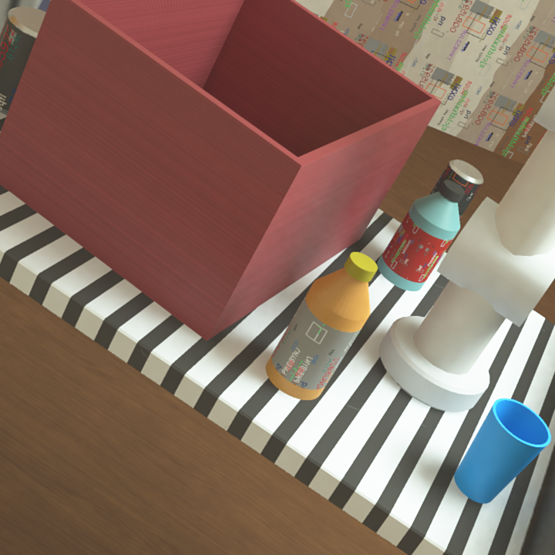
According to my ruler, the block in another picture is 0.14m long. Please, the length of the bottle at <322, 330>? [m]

It's 0.163m long.

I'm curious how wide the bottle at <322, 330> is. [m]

The bottle at <322, 330>: about 0.062m.

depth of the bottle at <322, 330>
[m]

1.054m from the camera.

